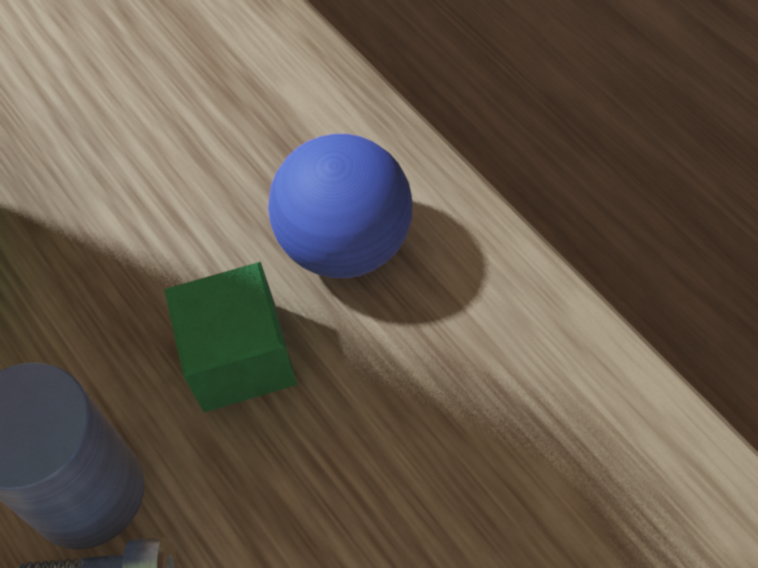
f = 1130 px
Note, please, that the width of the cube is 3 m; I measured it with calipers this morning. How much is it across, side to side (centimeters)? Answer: About 3 centimeters, going by the photo. Is 3 m a typo?
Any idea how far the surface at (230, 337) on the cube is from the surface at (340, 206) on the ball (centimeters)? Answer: 4 centimeters
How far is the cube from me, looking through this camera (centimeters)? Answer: 29 centimeters
